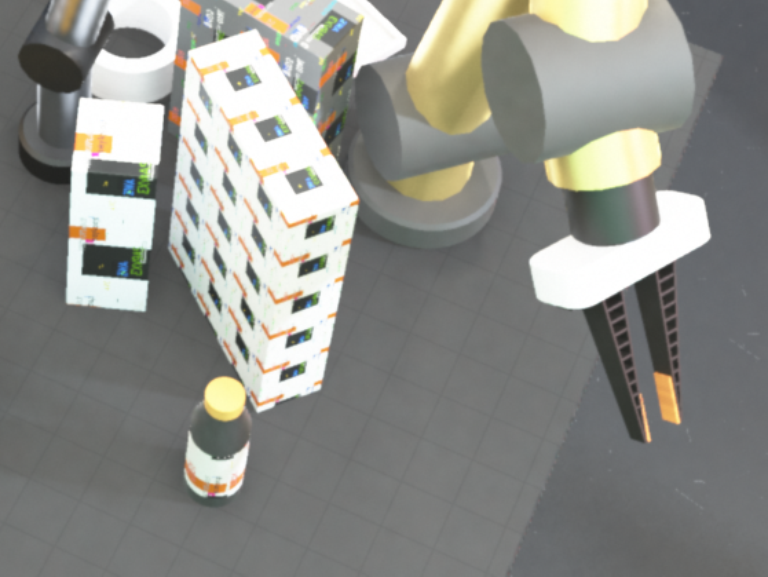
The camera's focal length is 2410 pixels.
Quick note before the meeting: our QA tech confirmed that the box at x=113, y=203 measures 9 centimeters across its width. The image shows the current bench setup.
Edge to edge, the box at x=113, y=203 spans 9 centimeters.
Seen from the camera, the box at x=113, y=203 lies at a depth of 267 centimeters.
